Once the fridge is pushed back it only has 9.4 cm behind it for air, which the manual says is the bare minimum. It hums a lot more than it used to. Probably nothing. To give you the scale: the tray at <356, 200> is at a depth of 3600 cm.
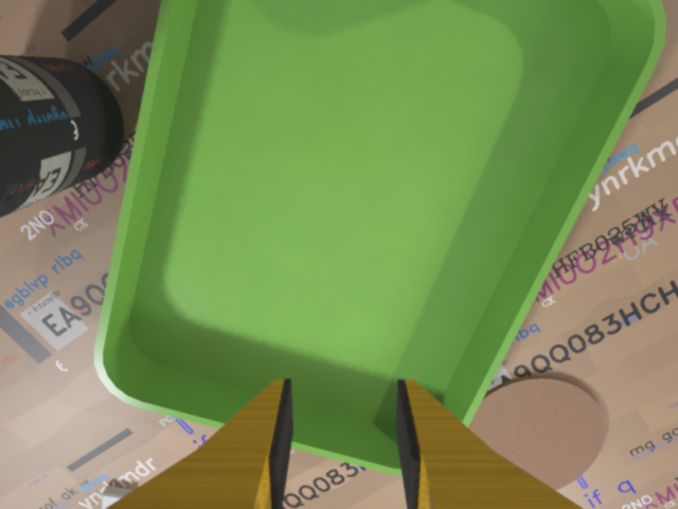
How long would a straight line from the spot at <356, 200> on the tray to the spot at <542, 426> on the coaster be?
Around 21.1 cm, point to point.

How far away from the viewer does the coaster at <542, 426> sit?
Looks like 35 cm.

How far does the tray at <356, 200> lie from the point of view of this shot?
About 29.3 cm, going by the photo. Is 3600 cm a typo?

